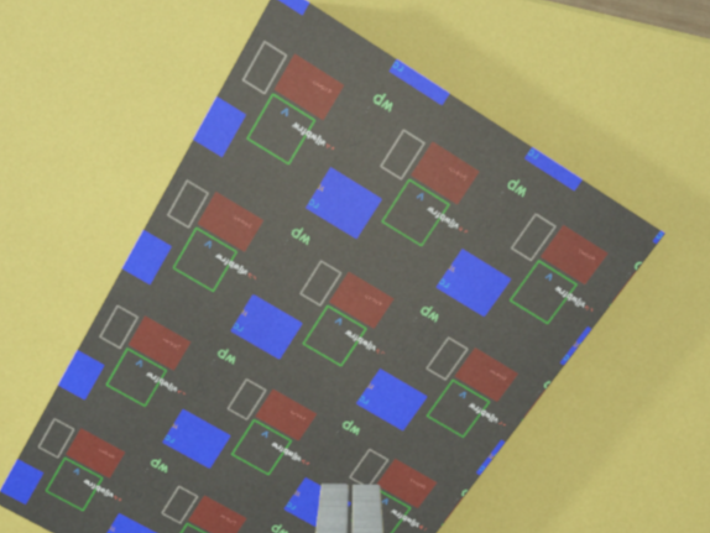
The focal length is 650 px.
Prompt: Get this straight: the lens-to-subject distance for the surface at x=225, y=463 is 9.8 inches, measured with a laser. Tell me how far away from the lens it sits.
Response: 9.8 inches.

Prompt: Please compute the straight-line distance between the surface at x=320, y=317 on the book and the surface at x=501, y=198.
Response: 3 inches.

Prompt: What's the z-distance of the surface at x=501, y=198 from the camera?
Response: 8.5 inches.

